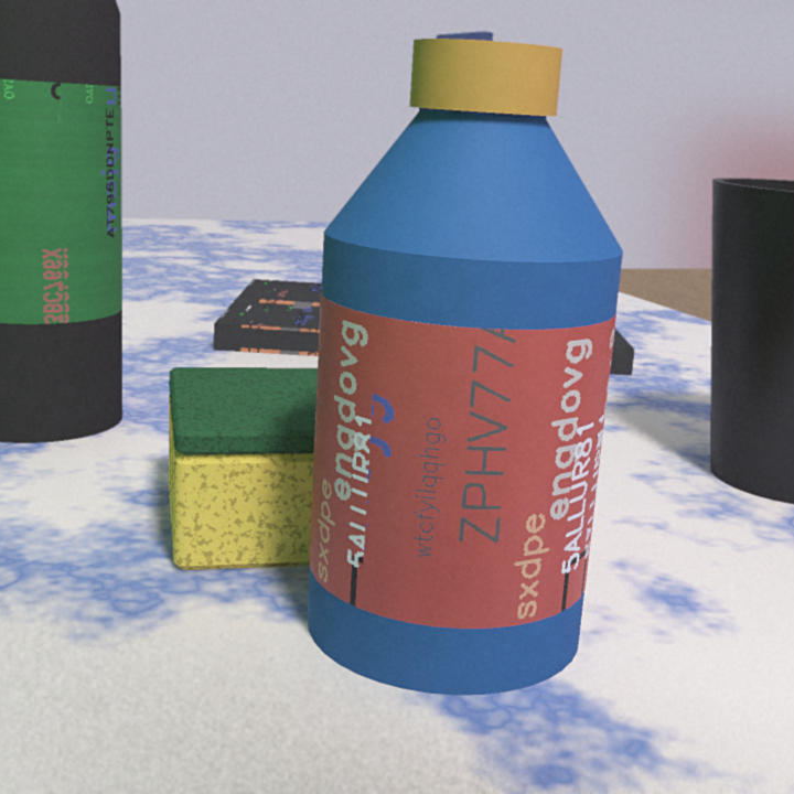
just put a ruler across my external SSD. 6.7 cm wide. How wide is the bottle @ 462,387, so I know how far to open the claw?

I'd put it at 5.9 cm.

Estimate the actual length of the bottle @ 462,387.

12.9 cm, roughly.

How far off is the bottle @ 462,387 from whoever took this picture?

Looks like 20.8 cm.

